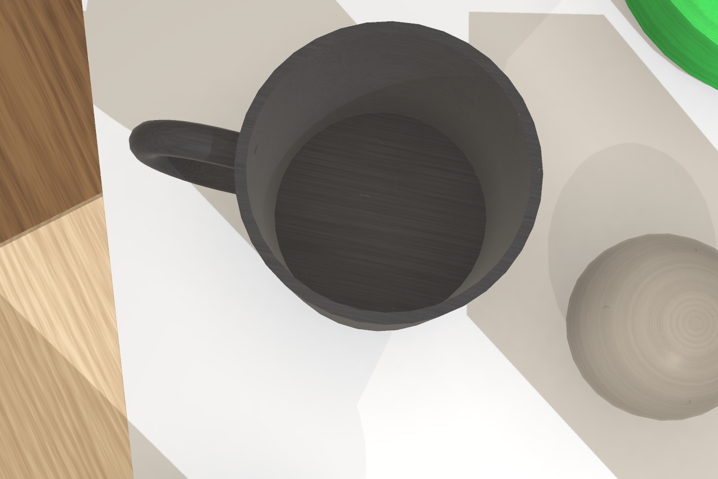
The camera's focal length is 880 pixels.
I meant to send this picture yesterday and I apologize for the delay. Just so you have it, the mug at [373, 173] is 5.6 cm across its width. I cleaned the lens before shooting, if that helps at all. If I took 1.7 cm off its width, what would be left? 3.9 cm
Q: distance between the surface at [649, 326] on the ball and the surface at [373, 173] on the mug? approximately 7.6 cm
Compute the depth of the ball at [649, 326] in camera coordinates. approximately 17.6 cm
